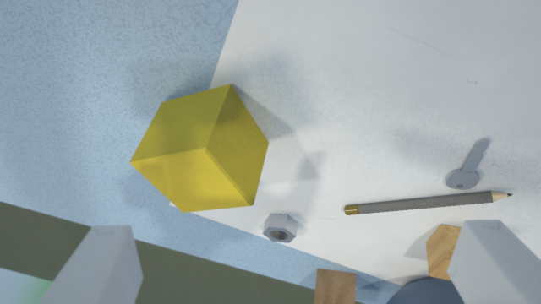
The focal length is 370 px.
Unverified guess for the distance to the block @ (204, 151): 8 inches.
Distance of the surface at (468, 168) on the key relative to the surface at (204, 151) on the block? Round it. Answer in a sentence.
The surface at (204, 151) on the block and the surface at (468, 168) on the key are 6 inches apart.
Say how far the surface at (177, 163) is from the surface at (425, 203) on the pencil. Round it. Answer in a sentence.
Going straight from the surface at (425, 203) on the pencil to the surface at (177, 163) covers 7 inches.
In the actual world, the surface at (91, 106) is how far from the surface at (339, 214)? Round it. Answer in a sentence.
The distance from the surface at (91, 106) to the surface at (339, 214) is 8 inches.
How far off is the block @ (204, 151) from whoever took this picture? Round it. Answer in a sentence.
The z-distance from the camera to the block @ (204, 151) is 7 inches.
